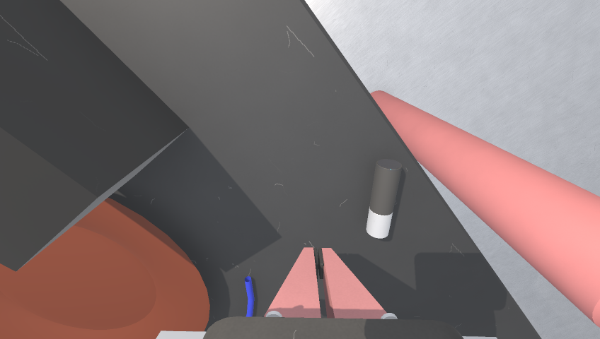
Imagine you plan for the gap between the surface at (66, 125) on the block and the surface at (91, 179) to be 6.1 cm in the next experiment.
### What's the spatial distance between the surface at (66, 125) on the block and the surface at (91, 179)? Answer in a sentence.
It comes to 2 cm.

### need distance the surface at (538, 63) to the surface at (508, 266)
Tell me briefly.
Roughly 92.9 cm in a straight line.

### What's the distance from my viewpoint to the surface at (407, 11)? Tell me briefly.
Depth: 69.2 cm.

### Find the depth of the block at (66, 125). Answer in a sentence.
Its depth is about 7.7 cm.

